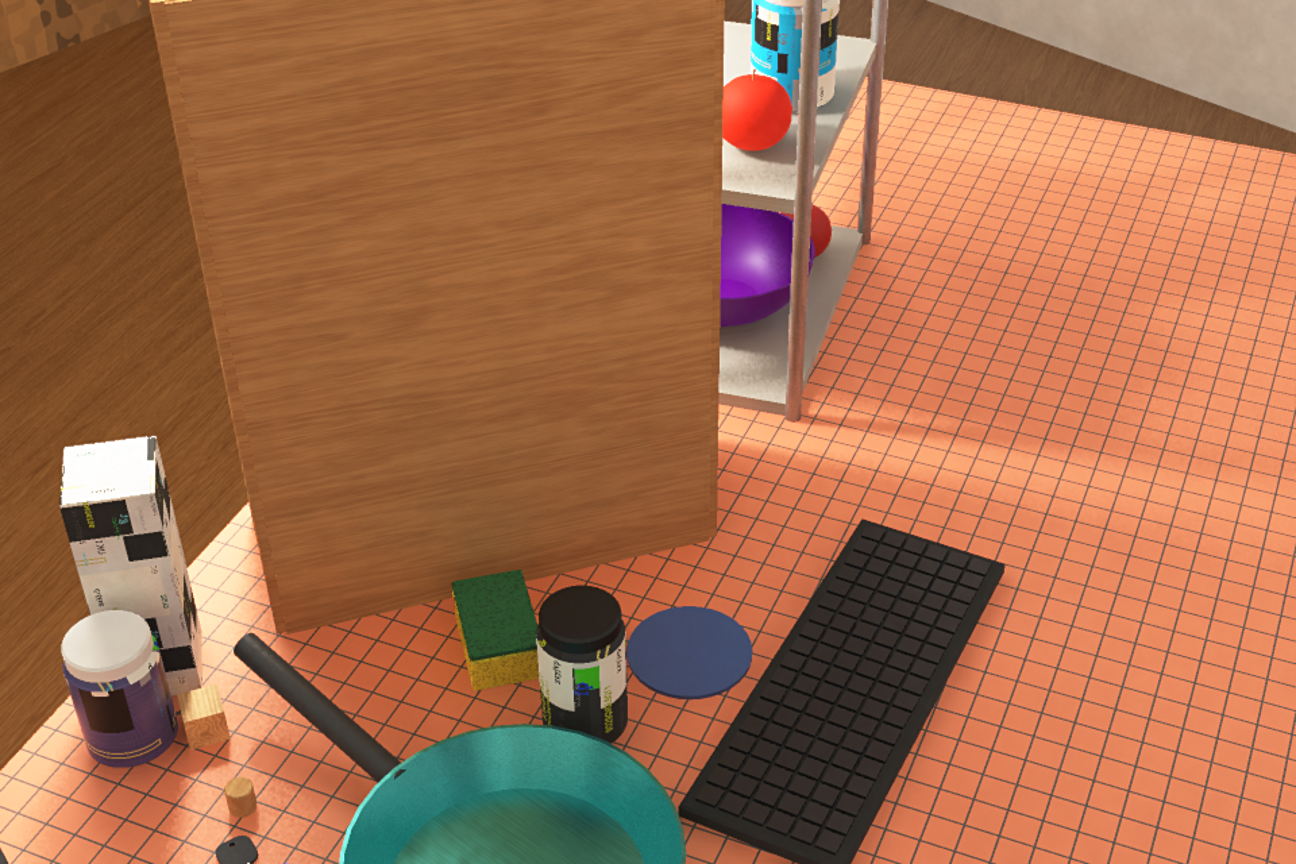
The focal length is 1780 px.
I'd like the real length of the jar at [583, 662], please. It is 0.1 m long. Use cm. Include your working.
True span = 10.0 cm (given)
No estimate is needed, so the answer is 10.0 cm.
